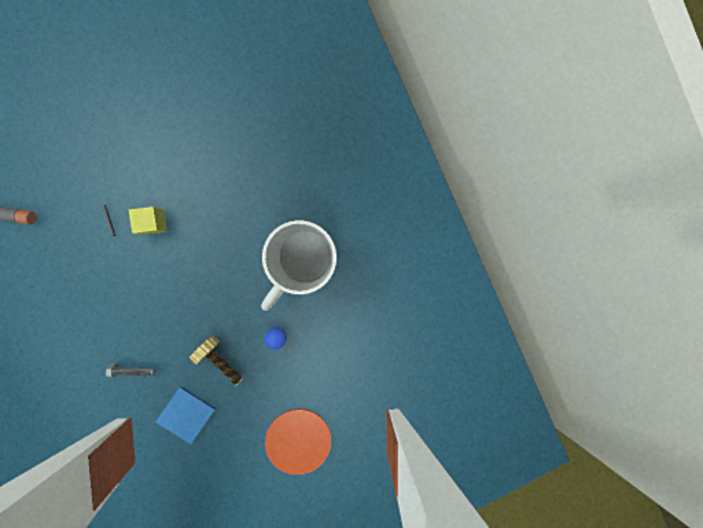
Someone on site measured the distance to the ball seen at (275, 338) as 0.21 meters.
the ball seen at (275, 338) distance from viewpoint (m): 0.21
